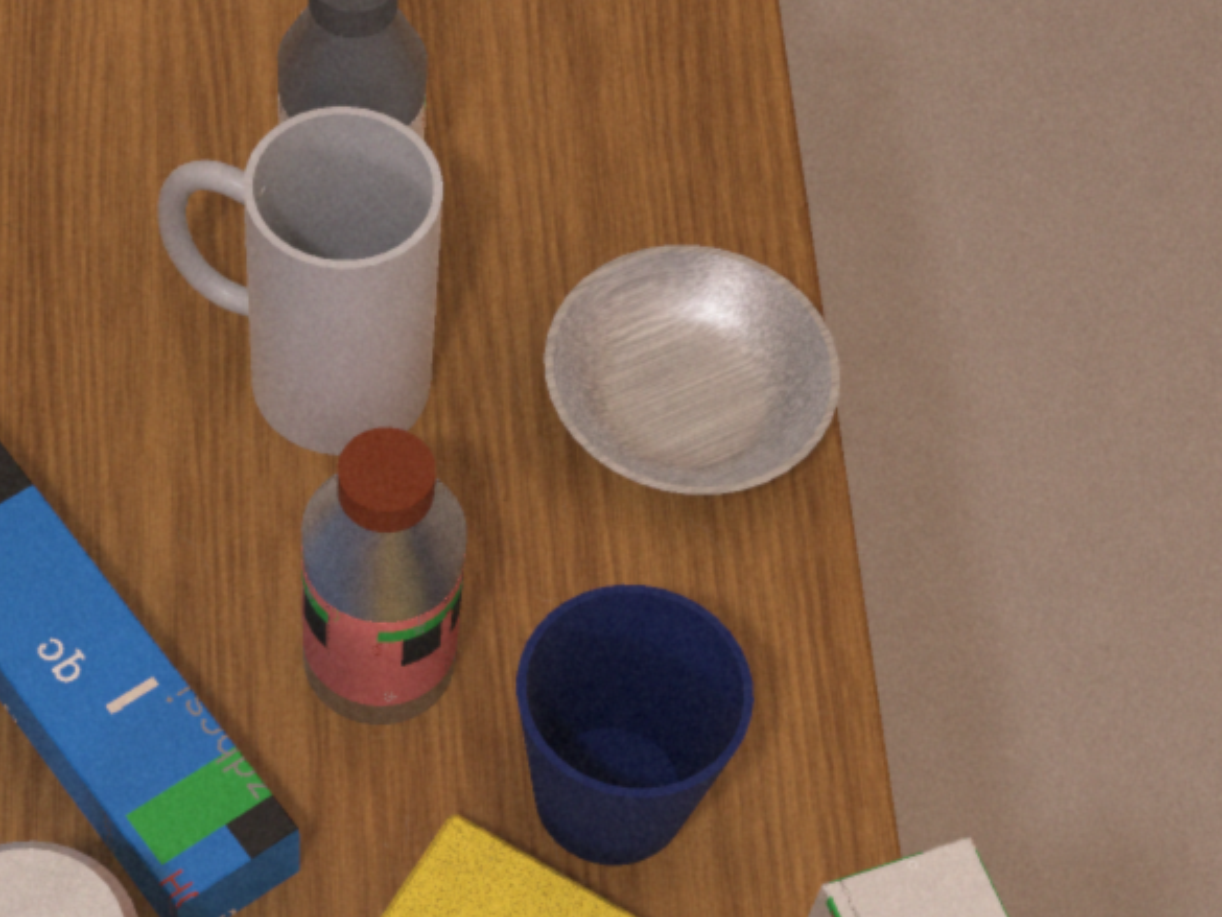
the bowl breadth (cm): 10.5
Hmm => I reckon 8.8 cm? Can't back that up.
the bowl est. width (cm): 10.5
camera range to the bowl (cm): 99.4
